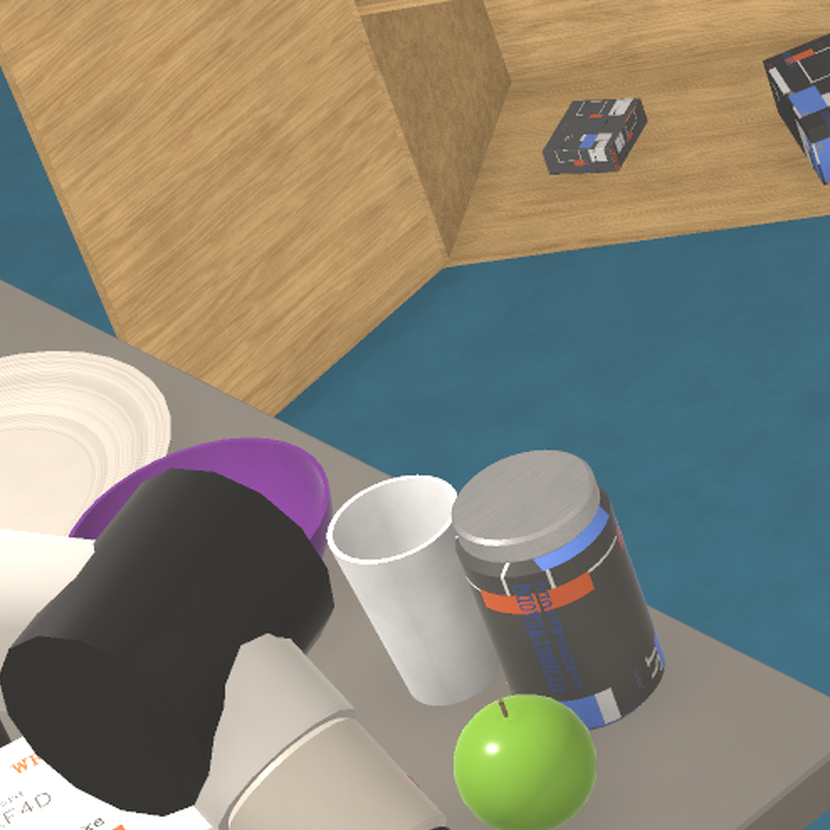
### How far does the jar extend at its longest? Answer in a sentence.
The span of the jar along its longest direction is 0.15 meters.

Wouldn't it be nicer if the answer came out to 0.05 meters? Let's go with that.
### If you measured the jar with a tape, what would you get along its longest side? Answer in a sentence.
The longest visible dimension of the jar is 0.15 meters.

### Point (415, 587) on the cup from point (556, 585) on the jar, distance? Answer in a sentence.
The distance from point (415, 587) on the cup to point (556, 585) on the jar is 0.09 meters.

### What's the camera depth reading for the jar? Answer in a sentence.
The z-distance from the camera to the jar is 2.19 meters.

